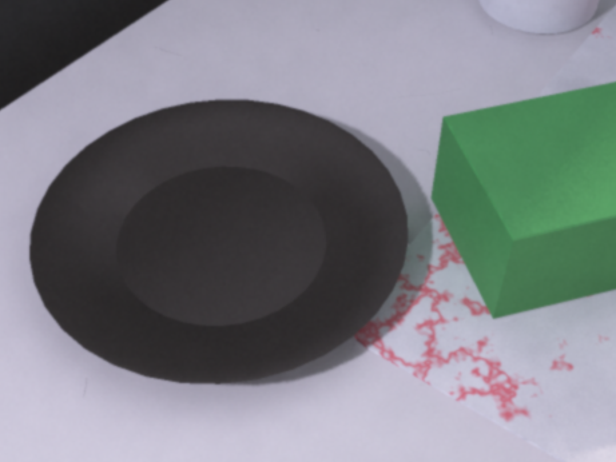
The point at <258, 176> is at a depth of 20.4 inches.
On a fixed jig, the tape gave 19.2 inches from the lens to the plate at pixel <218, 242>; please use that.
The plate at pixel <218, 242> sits 19.2 inches from the camera.
